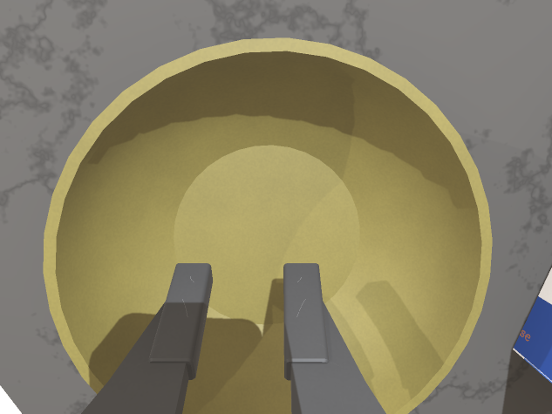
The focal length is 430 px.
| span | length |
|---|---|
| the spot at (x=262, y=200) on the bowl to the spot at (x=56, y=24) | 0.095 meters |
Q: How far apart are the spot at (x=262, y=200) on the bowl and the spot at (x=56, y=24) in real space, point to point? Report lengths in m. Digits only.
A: 0.095
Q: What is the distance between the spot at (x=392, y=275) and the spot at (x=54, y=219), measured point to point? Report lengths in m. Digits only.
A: 0.118
